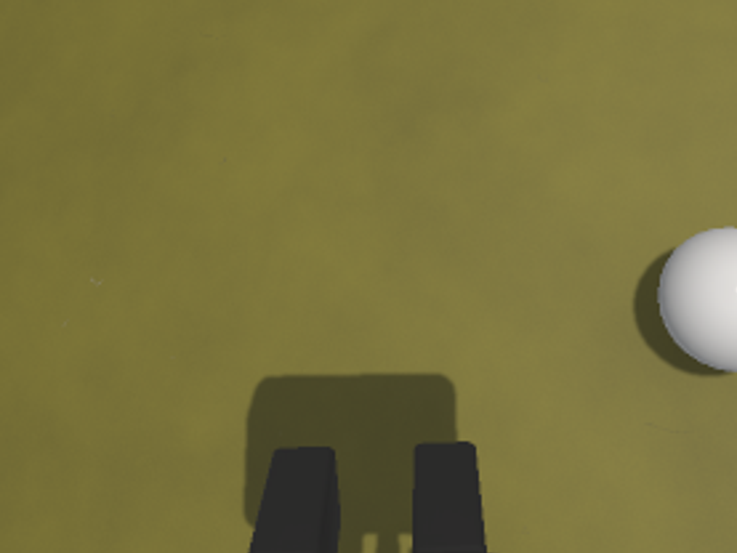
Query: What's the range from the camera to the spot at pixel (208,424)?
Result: Somewhere near 0.289 m.
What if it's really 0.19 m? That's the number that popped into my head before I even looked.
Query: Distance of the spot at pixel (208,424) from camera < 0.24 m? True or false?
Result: False.
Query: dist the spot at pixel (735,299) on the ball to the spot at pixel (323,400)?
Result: Roughly 0.137 m in a straight line.
